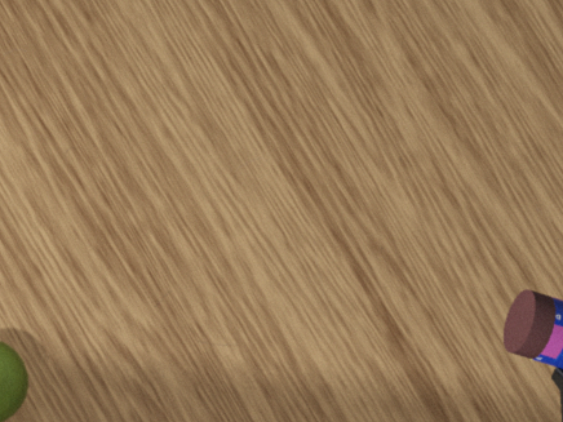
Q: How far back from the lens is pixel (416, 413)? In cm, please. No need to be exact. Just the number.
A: 242
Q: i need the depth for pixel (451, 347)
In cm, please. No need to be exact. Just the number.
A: 243
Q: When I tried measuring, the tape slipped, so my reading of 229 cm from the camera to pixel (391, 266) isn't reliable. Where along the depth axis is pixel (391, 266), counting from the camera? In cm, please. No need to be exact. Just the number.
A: 245
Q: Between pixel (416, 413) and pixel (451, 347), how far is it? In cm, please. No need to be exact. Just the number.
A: 6
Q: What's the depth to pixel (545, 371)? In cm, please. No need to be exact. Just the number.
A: 243
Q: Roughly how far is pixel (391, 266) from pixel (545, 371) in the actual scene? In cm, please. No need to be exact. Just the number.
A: 14
